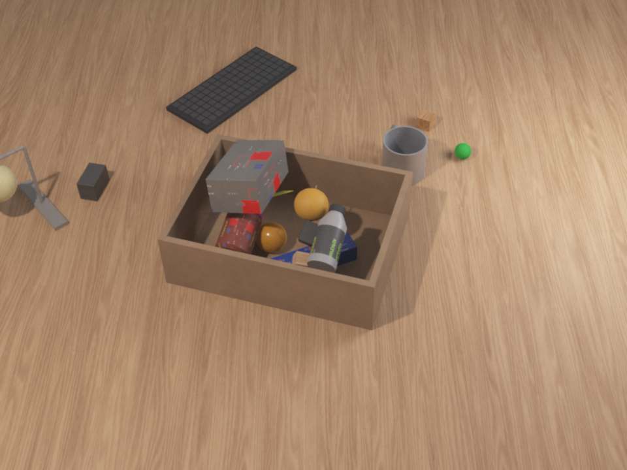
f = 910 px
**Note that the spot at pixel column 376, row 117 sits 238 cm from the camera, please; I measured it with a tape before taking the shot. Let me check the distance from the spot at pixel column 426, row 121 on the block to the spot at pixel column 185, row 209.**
70 cm

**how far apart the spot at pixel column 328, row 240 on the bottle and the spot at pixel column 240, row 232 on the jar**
It comes to 21 cm.

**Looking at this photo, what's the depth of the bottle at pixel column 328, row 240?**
That's 188 cm.

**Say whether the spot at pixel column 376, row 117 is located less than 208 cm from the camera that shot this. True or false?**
False

